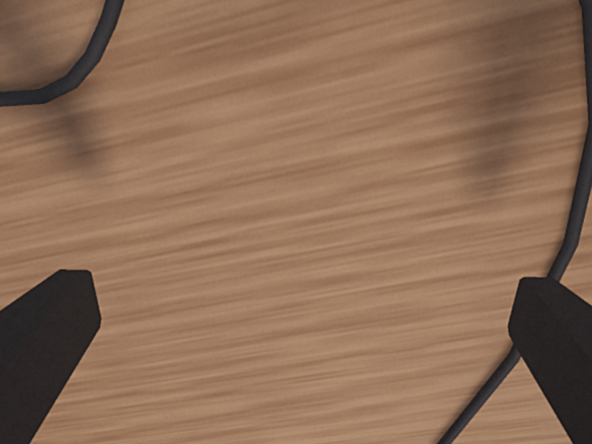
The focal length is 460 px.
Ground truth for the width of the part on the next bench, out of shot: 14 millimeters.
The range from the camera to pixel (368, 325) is 146 millimeters.
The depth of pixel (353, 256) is 134 millimeters.
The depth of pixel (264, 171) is 123 millimeters.
